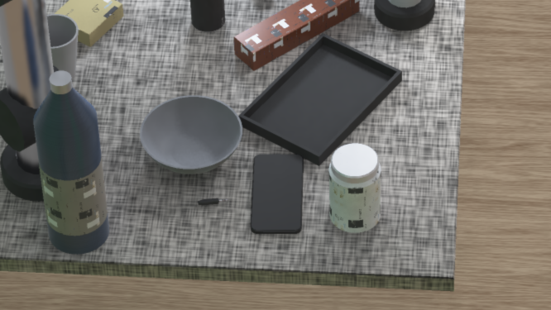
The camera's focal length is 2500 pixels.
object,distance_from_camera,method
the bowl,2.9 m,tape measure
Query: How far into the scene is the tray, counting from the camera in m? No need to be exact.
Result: 2.9
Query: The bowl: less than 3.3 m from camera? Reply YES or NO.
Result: YES
